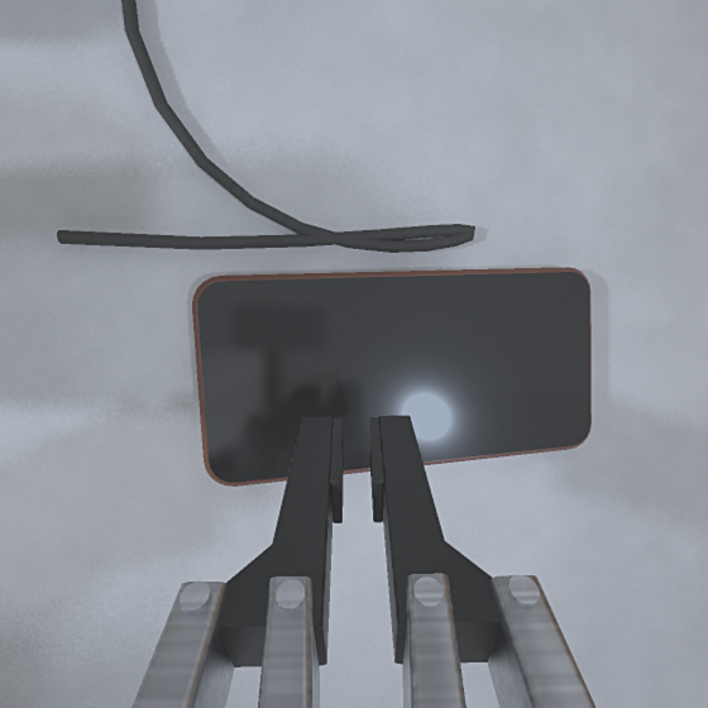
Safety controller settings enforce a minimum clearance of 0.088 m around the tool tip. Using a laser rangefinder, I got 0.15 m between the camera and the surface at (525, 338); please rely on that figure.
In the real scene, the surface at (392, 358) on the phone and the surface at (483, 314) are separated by 0.037 m, point to point.
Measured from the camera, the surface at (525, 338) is 0.15 m away.
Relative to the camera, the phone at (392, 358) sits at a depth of 0.141 m.
